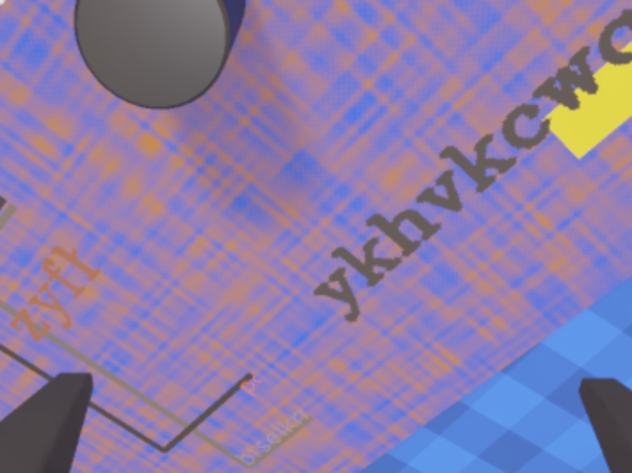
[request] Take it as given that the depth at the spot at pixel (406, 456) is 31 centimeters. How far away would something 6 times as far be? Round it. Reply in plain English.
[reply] That would be 186 centimeters.
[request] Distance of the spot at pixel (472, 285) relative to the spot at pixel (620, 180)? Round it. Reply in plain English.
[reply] Straight line: 6 centimeters.
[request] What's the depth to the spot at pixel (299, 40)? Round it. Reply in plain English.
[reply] 23 centimeters.
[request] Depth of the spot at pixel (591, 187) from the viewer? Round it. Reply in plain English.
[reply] Depth: 25 centimeters.
